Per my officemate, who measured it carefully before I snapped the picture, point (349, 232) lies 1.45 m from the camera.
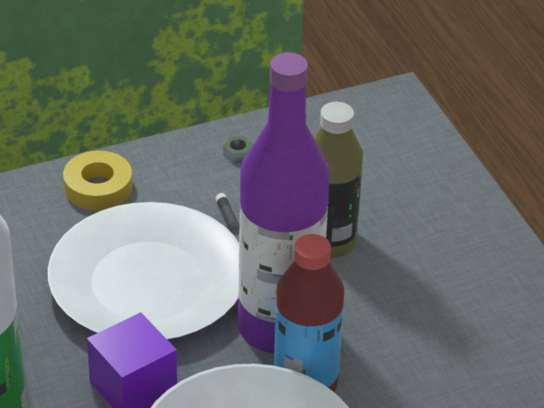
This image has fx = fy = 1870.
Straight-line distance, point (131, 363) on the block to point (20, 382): 0.08 m.
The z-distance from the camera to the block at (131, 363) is 1.31 m.
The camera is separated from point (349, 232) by 1.45 m.
